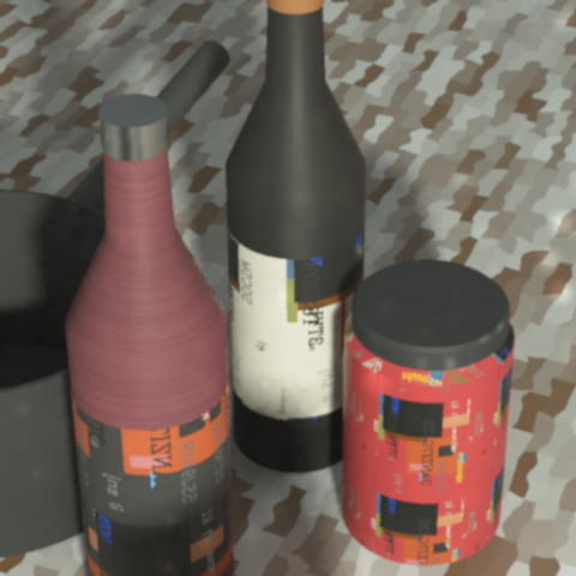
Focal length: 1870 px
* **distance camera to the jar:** 95.1cm
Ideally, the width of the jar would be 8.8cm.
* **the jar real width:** 8.7cm
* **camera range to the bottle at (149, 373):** 85.8cm
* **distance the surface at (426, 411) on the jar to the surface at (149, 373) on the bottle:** 16.1cm
